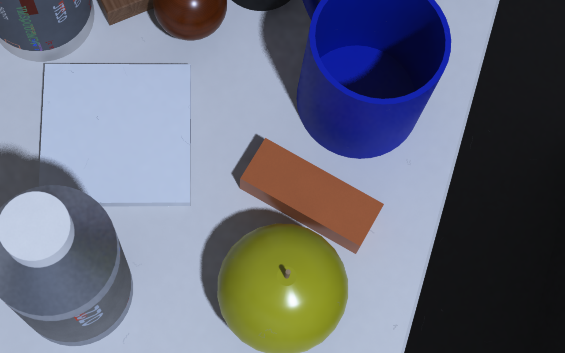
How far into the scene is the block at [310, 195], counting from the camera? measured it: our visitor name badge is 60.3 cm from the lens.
56 cm.
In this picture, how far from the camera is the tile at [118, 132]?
57.6 cm.
